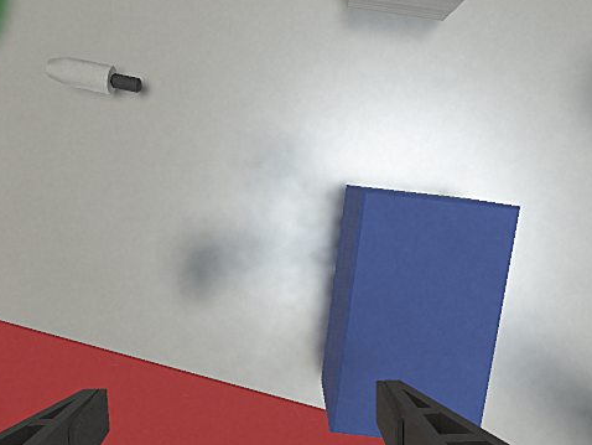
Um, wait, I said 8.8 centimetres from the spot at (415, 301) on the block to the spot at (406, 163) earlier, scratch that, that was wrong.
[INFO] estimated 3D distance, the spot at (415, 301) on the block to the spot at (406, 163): 6.5 centimetres
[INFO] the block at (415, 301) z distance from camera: 17 centimetres
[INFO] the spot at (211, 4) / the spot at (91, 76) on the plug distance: 5.3 centimetres
